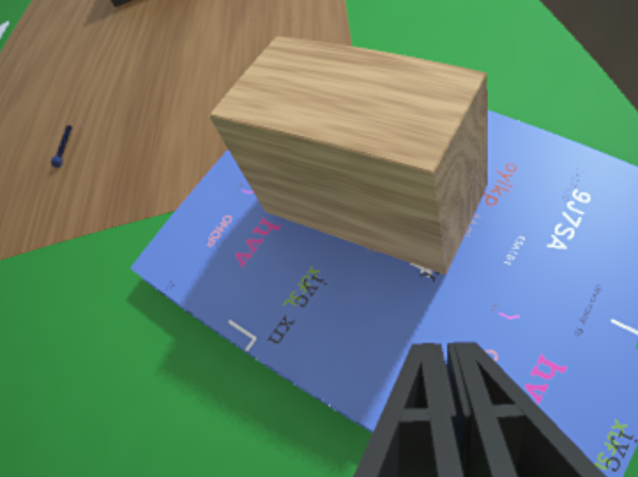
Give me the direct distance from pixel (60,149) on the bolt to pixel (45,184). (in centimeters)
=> 2.2 centimeters
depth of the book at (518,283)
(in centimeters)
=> 15.8 centimeters
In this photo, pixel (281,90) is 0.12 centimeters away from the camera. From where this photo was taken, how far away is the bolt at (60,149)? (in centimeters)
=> 27.3 centimeters
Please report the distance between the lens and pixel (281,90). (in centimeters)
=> I think there's been a mix-up: it looks like 15.3 centimeters, not 0.12 centimeters.
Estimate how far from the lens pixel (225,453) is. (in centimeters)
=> 16.5 centimeters
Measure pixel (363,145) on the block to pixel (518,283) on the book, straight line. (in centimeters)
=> 6.9 centimeters
